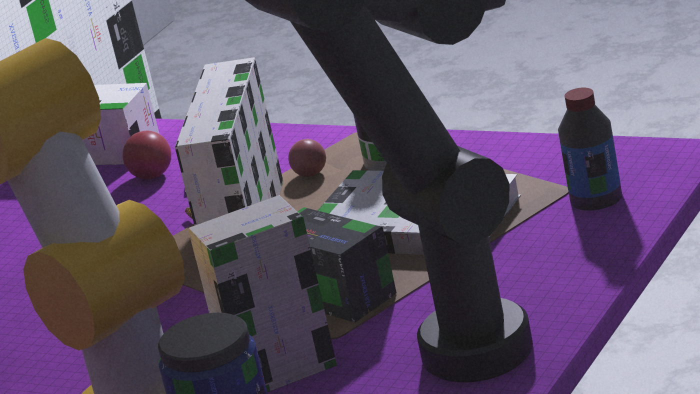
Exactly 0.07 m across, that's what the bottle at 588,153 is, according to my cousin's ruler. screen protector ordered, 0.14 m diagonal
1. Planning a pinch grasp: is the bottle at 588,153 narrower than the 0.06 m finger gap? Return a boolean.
false
